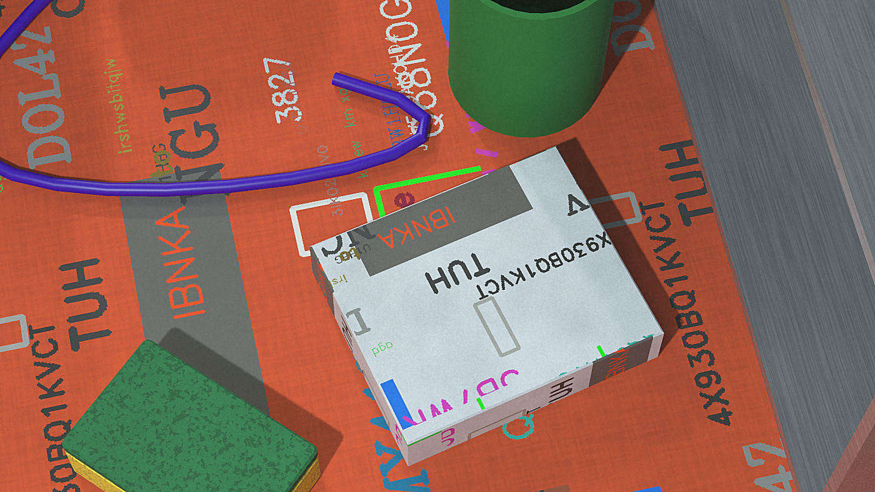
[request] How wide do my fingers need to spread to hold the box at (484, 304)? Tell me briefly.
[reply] Around 0.117m, I'd say.
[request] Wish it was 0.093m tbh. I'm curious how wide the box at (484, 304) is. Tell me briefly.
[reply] 0.117m or so.
